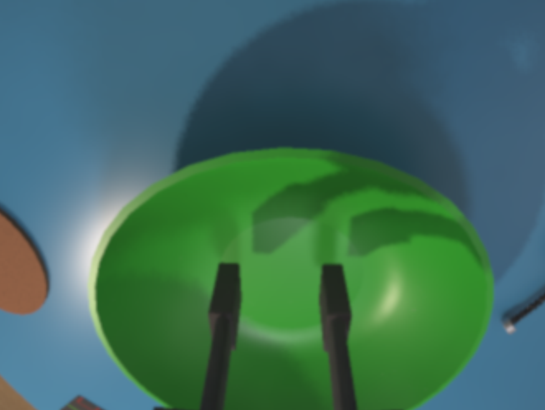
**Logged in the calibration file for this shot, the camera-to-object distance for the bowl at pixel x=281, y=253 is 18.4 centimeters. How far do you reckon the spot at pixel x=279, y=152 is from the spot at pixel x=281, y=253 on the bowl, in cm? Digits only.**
7.8

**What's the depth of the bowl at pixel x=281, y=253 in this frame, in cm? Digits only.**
18.4

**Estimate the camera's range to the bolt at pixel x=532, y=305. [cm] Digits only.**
19.5

